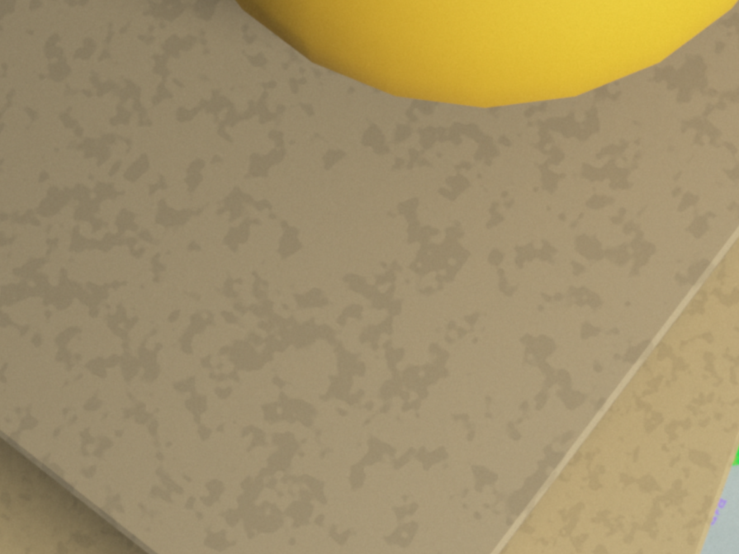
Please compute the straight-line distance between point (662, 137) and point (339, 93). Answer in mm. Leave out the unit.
43

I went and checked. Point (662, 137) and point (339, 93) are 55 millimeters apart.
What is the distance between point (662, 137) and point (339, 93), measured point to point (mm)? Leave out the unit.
55

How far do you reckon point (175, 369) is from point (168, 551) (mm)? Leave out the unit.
30

